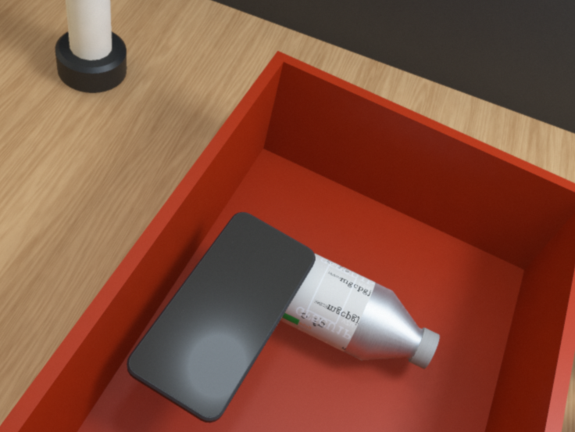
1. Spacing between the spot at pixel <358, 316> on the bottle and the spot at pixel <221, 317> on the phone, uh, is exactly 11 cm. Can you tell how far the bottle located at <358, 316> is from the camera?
54.2 cm
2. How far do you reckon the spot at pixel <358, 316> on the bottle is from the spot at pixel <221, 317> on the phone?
11 cm
